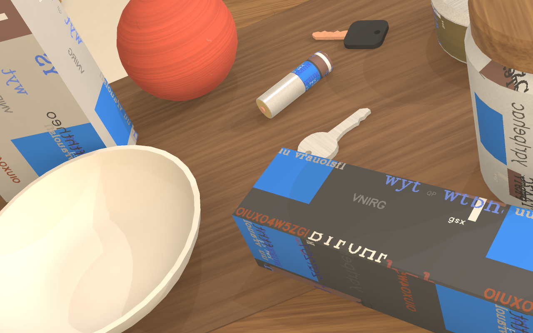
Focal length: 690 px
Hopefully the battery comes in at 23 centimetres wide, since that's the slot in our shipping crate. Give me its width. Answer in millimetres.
14 millimetres
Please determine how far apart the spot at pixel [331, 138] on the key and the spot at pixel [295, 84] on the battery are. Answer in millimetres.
47 millimetres
